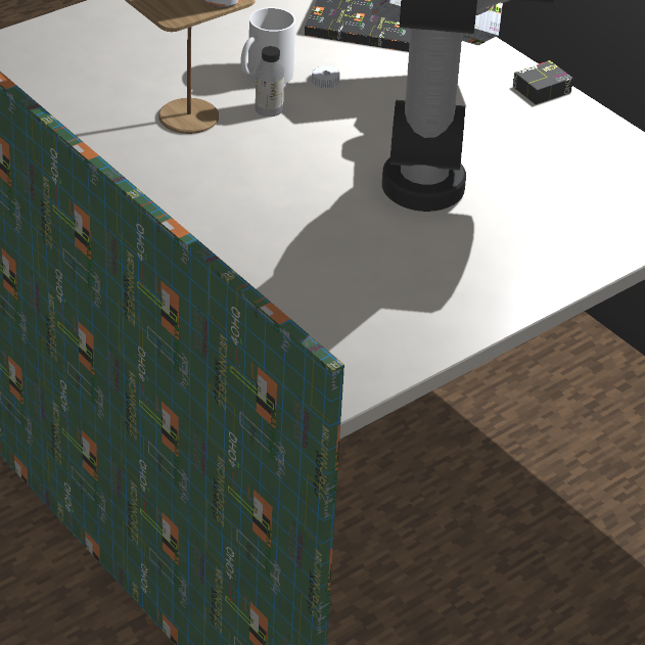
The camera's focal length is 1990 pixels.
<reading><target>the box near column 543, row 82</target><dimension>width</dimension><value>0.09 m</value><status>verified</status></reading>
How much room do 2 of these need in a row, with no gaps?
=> It works out to 0.18 m.
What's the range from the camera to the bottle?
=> 3.22 m from the camera.
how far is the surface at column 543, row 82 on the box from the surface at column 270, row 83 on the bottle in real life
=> I get 0.47 m.
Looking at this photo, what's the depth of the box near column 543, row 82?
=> Depth: 3.34 m.
